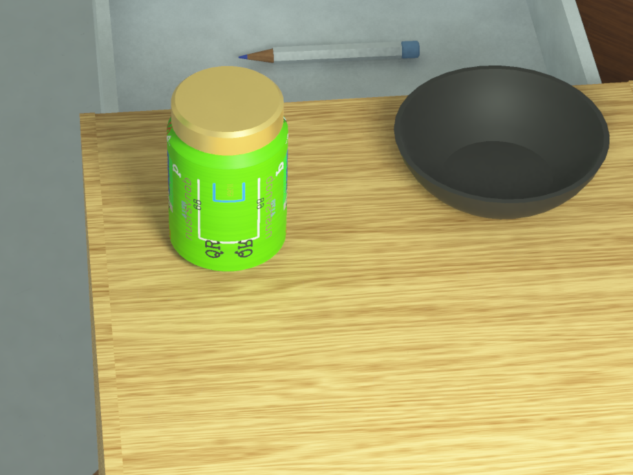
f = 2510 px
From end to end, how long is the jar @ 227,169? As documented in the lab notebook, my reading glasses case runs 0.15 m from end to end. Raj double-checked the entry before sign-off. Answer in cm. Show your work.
Distance ≈ 126.9 cm
Opposite edges: (227, 66), (227, 271)
Span in pixels = 271 - 66 = 205 px
Physical span = distance * span in pixels / focal length = 126.9 * 205 / 2510 = 10.4 cm
